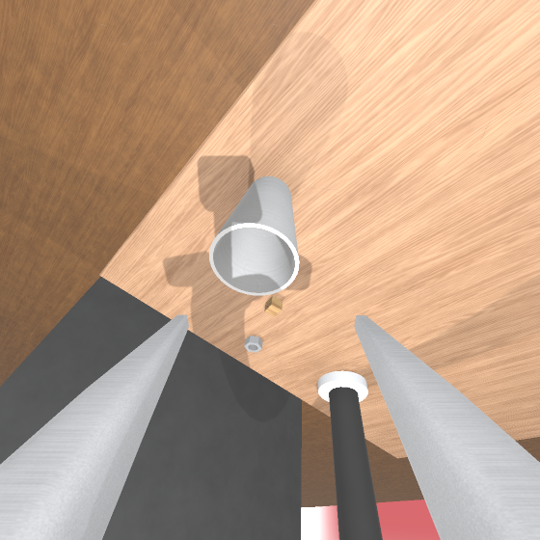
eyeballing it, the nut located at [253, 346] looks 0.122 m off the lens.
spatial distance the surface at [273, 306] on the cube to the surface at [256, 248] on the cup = 0.131 m.
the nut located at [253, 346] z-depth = 0.447 m.
